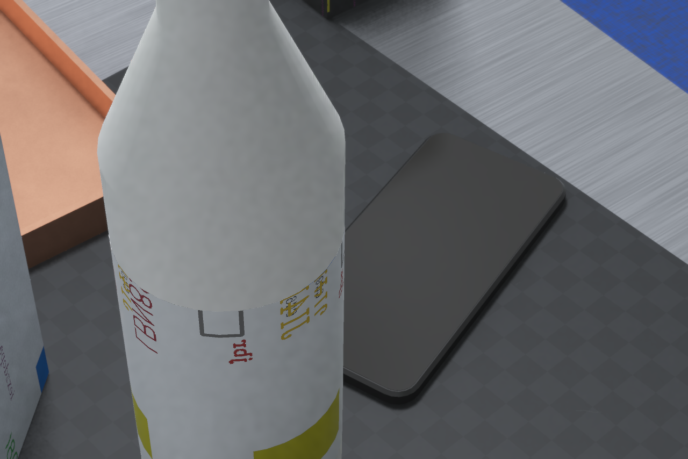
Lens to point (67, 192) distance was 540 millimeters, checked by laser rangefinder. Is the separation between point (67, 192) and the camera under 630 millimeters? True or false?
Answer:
True
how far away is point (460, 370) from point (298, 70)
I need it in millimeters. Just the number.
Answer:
177
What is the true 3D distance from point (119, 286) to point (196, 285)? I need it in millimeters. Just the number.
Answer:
32
